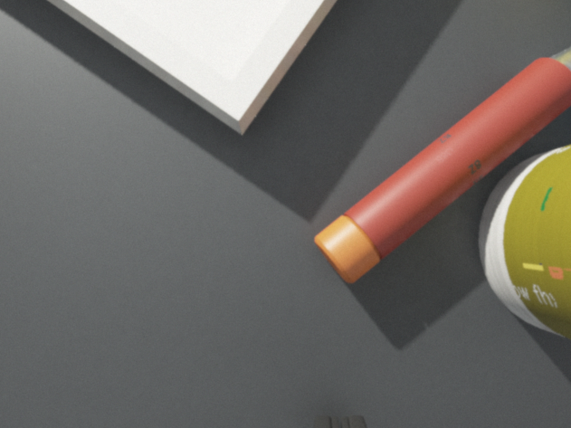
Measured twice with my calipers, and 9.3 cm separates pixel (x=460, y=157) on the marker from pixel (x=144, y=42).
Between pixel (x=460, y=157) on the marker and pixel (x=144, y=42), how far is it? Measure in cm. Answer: 9.3 cm
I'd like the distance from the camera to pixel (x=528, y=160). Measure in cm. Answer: ~14.3 cm
